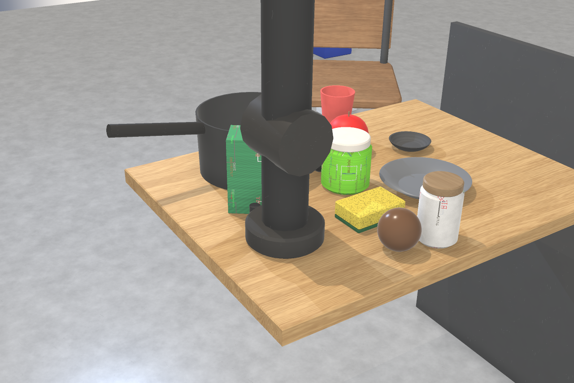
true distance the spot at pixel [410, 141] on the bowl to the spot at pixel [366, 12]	1177 mm.
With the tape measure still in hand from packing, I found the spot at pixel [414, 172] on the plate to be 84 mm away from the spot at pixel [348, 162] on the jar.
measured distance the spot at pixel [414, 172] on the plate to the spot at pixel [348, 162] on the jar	84 mm.
